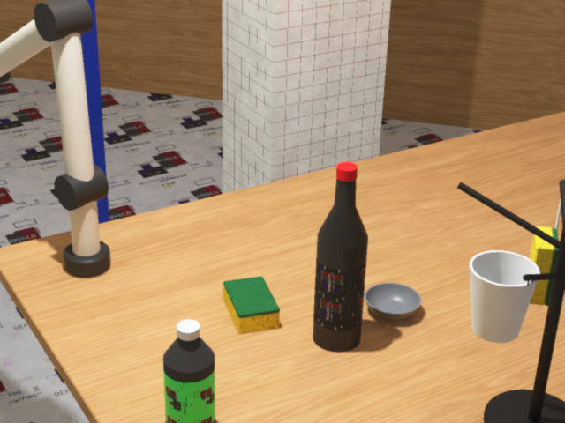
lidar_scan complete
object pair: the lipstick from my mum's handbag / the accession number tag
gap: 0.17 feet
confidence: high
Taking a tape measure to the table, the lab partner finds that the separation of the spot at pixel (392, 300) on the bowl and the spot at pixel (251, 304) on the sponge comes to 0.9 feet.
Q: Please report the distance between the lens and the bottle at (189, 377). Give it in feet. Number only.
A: 4.7
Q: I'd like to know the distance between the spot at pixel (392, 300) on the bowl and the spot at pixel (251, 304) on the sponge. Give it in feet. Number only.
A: 0.9
